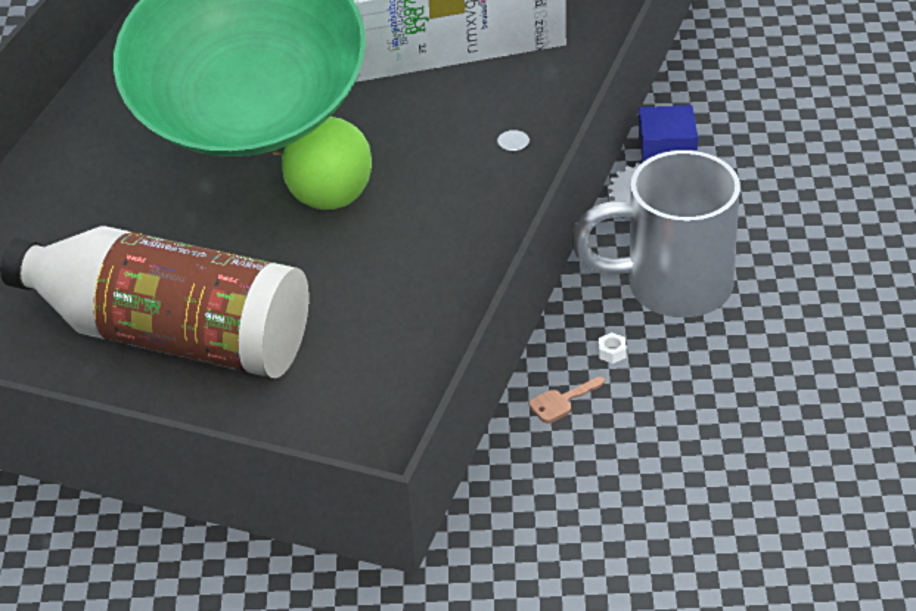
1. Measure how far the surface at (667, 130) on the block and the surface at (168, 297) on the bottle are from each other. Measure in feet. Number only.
1.2
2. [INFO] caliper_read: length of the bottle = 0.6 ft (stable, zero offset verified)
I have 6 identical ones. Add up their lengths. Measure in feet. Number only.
3.6
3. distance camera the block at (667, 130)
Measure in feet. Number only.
4.3
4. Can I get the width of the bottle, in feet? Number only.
0.2
